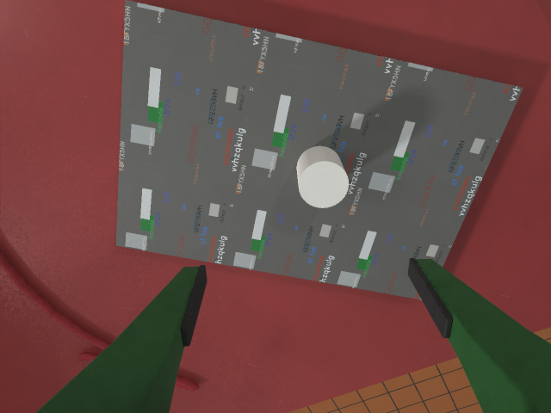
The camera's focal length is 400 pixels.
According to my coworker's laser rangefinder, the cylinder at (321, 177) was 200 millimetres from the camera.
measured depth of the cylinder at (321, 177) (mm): 200
